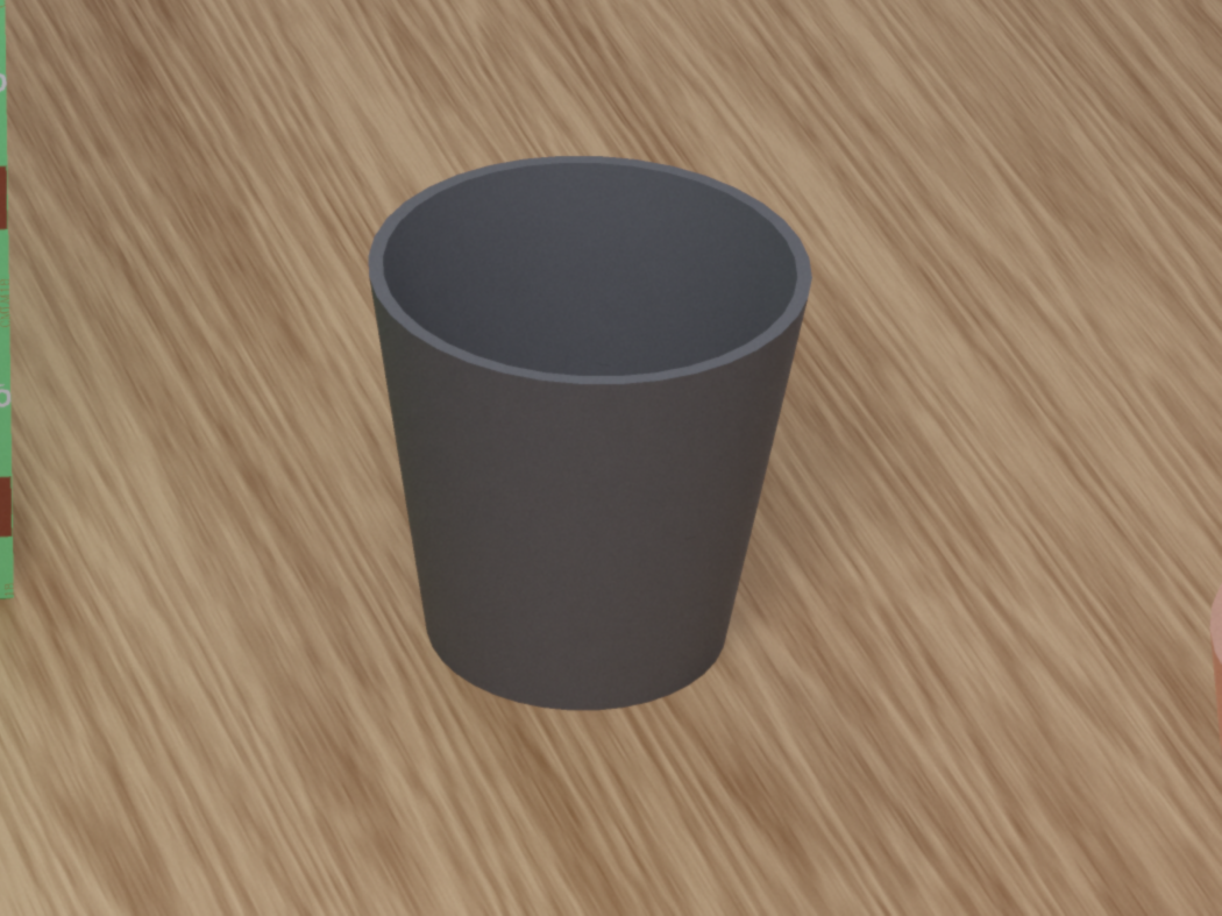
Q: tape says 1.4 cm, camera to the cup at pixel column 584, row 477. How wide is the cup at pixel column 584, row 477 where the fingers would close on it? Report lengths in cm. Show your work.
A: 1.4 cm can't be right, so I'll go by the picture.
Depth ≈ 141.3 cm
Edge pixels: (386, 383), (765, 475)
Size in pixels = √((765 − 386)² + (475 − 383)²) = 390 px
Focal length ≈ 6880 px
Actual size = depth × size in pixels / focal length = 141.3 × 390 / 6880 = 8.0 cm
